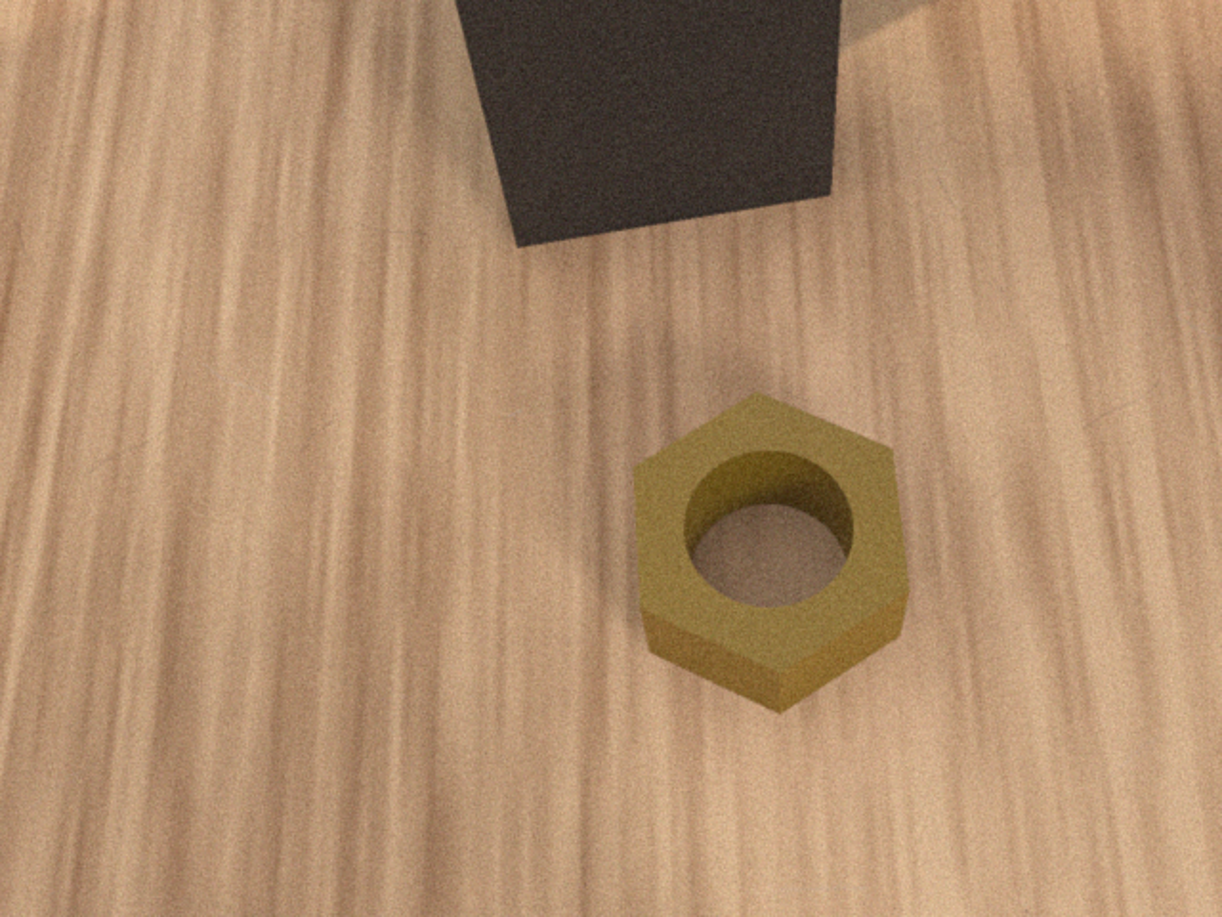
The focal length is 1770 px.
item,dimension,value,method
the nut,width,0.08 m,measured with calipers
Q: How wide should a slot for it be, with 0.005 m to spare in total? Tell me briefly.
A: That would be 0.085 m.
